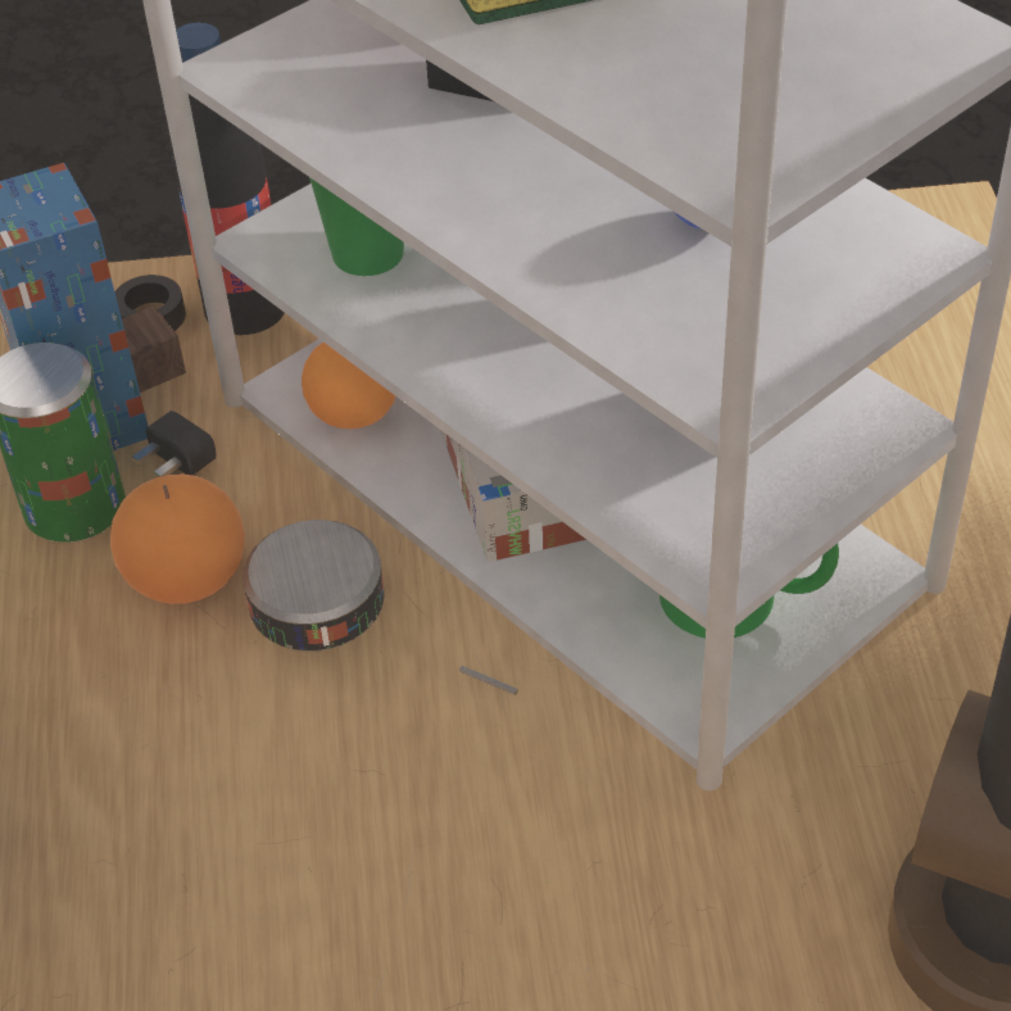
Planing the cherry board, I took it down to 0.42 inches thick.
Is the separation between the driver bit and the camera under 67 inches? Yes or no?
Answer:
Yes.
